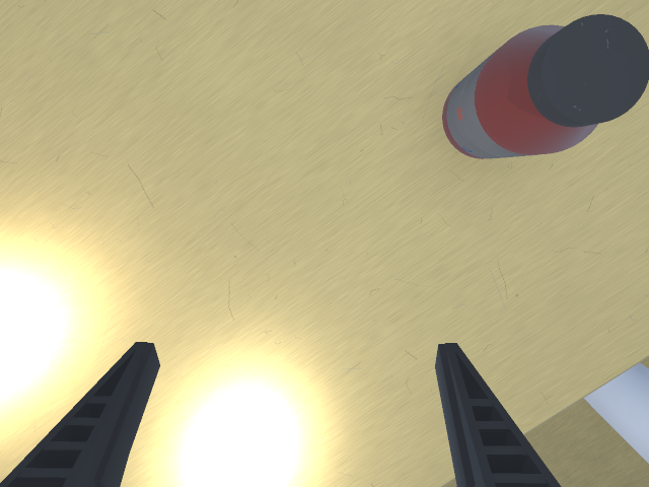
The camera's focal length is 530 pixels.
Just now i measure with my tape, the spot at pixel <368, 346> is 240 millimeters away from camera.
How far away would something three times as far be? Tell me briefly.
It works out to 720 millimeters.
